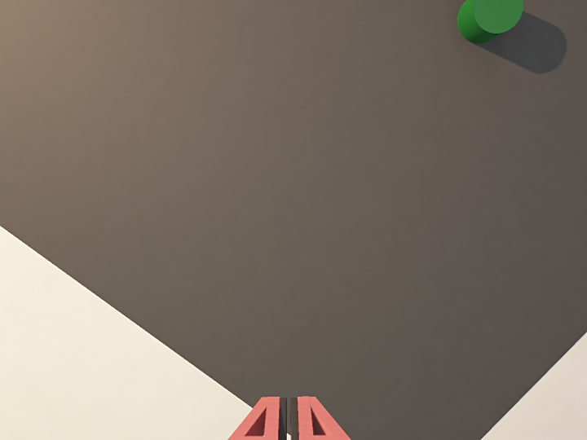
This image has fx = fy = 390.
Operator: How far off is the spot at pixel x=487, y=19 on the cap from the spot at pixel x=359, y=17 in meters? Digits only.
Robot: 0.059
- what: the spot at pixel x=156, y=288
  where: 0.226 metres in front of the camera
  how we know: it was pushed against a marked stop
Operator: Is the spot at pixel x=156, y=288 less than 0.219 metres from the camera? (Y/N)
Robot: N.
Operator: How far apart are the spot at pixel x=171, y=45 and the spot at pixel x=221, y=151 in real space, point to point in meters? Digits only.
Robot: 0.06
